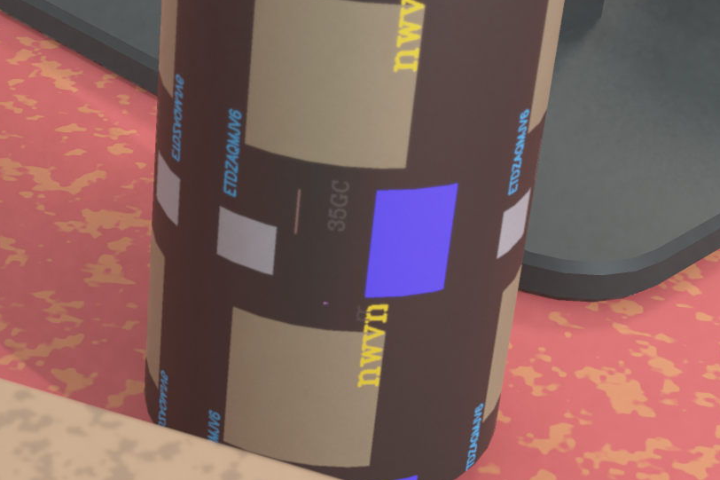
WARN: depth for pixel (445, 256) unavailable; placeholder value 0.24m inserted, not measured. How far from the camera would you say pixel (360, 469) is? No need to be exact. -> 0.32m
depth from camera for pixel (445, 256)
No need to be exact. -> 0.3m
